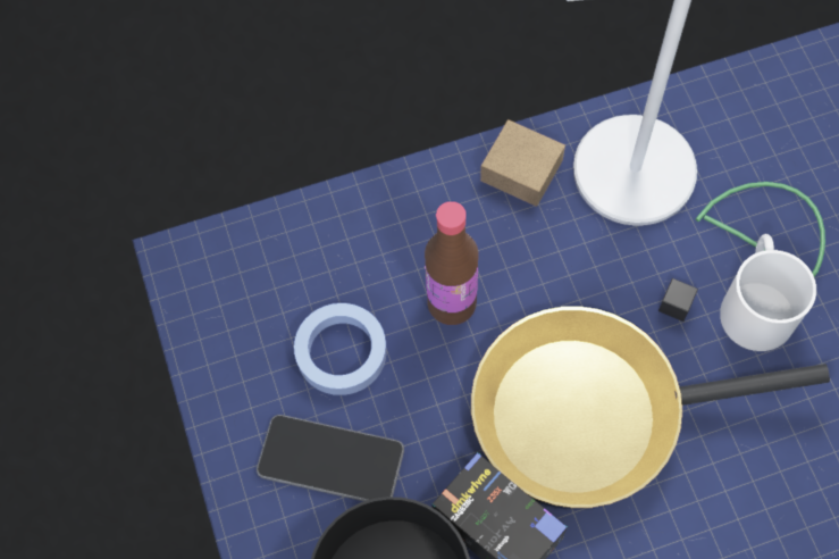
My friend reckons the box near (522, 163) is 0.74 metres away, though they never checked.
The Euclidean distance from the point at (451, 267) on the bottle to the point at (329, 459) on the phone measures 0.27 metres.
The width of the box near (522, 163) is 0.08 metres.
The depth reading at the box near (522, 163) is 1.45 metres.
